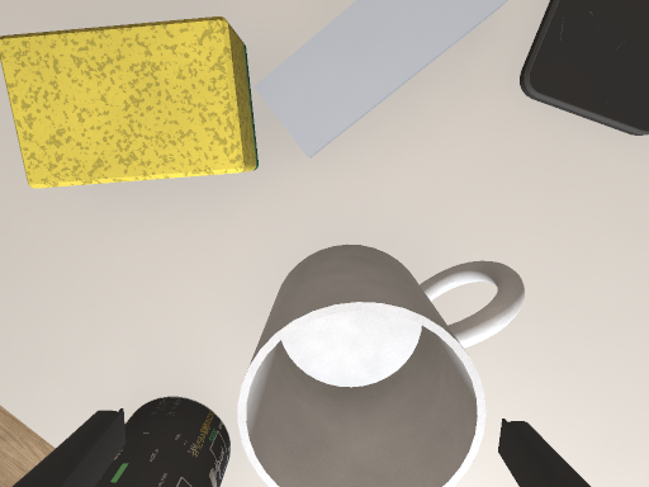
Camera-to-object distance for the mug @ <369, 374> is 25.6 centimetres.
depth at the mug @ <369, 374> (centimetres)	25.6
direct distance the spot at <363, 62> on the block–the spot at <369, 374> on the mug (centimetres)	18
